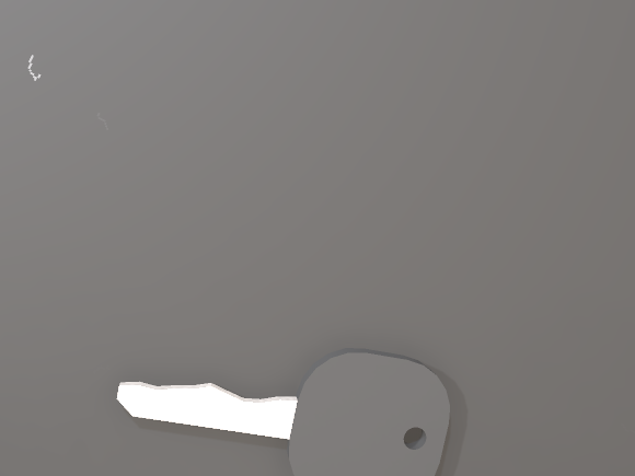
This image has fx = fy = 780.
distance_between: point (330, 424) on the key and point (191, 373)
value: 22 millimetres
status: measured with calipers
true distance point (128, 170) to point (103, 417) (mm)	36
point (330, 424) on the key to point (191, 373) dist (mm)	22
